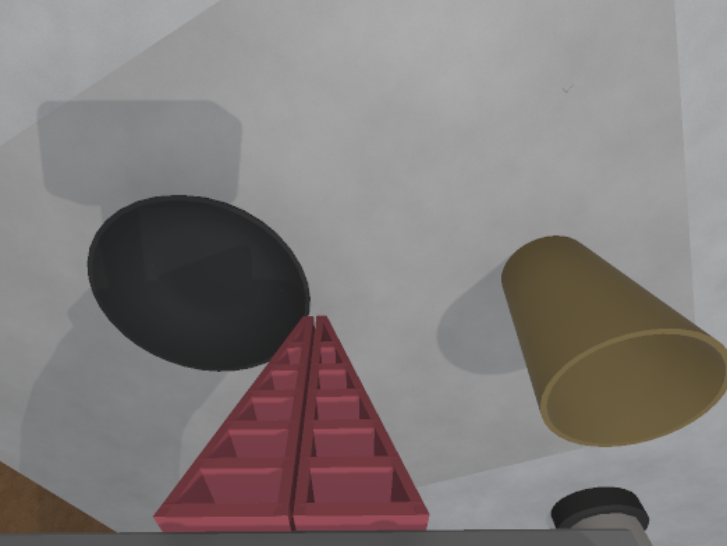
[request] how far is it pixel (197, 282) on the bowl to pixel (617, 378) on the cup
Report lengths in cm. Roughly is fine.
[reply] My estimate is 27 cm.
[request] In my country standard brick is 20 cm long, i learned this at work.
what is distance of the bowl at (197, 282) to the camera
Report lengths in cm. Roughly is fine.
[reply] 27 cm, roughly.
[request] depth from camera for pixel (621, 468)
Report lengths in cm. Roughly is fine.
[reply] The camera is 42 cm from pixel (621, 468).
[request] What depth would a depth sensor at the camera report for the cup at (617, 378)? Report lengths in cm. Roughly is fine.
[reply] Close to 24 cm.
